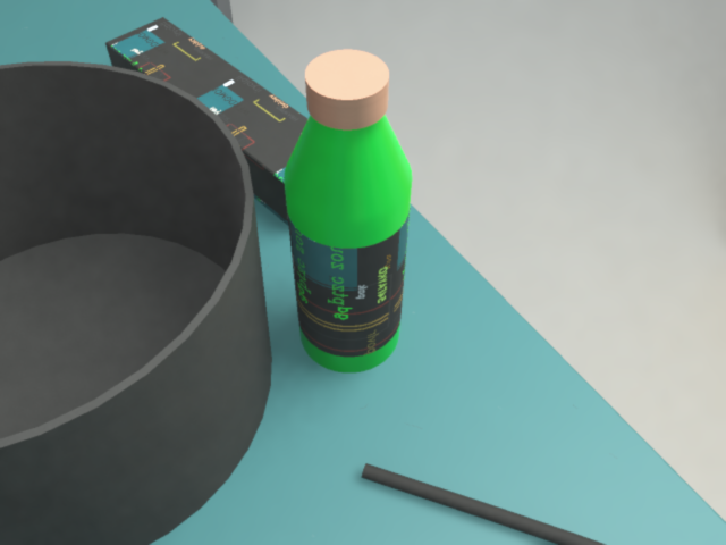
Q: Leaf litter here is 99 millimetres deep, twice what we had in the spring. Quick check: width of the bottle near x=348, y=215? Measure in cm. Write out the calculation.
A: Depth ~ 29.2 cm
Endpoints: (287, 211), (408, 211)
Apparent size = 408 - 287 = 121 px
Focal length ~ 720 px
Actual size = depth * apparent size / focal length = 29.2 * 121 / 720 = 4.9 cm
